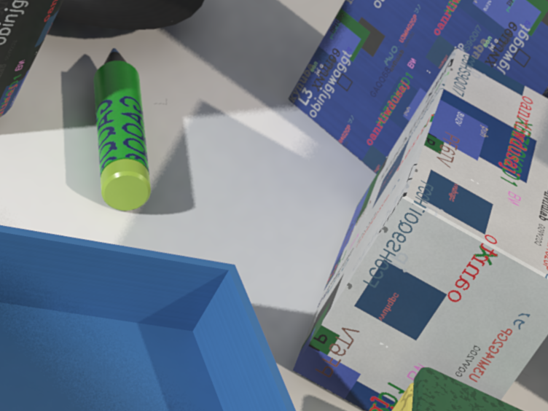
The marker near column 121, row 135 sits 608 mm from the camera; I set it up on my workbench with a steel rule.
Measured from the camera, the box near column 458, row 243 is 549 mm away.
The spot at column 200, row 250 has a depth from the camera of 605 mm.
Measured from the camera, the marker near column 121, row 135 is 608 mm away.
